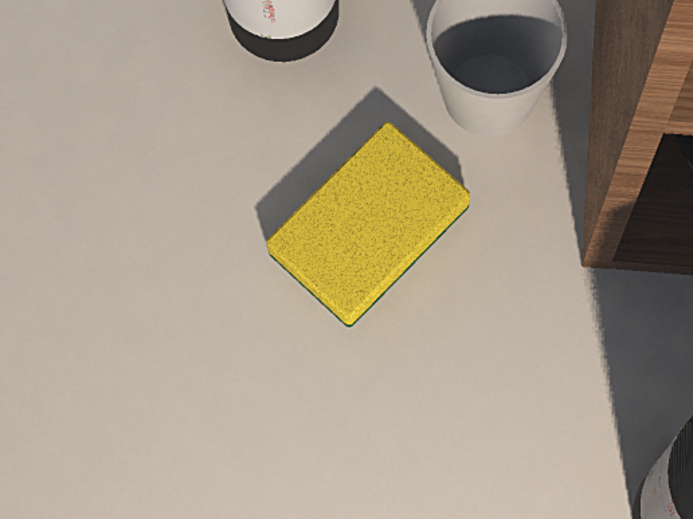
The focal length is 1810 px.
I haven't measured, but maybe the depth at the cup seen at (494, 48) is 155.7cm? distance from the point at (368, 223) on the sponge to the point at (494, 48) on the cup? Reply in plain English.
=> A string stretched from the point at (368, 223) on the sponge to the point at (494, 48) on the cup would measure 15.1cm.
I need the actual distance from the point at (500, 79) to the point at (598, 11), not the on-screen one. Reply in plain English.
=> Taking depth into account, the point at (500, 79) and the point at (598, 11) are 7.8cm apart.
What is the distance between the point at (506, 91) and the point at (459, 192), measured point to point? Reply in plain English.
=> The Euclidean distance from the point at (506, 91) to the point at (459, 192) measures 8.7cm.
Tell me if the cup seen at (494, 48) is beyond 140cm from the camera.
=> Nope.
